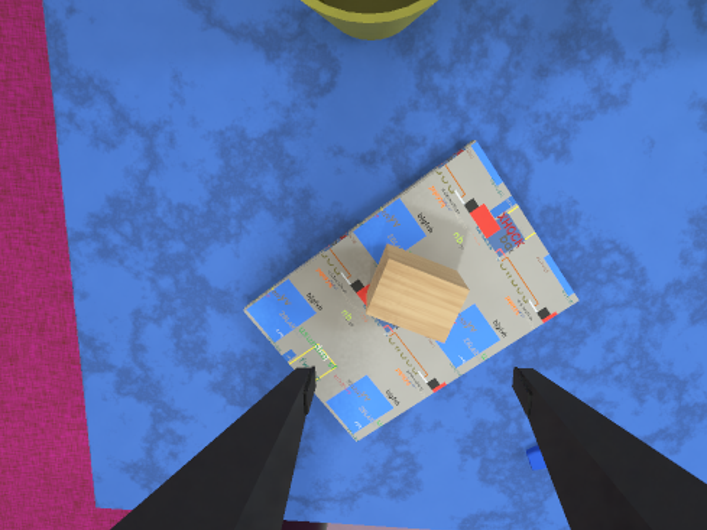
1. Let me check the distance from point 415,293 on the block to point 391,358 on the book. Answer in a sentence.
In the real scene, point 415,293 on the block and point 391,358 on the book are separated by 7 centimetres, point to point.
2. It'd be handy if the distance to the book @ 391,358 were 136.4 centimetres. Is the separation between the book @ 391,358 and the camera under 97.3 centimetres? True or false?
True
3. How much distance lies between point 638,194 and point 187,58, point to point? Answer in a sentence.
Taking depth into account, point 638,194 and point 187,58 are 27.4 centimetres apart.
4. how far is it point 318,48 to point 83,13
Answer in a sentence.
Between point 318,48 and point 83,13, the distance is 12.9 centimetres.
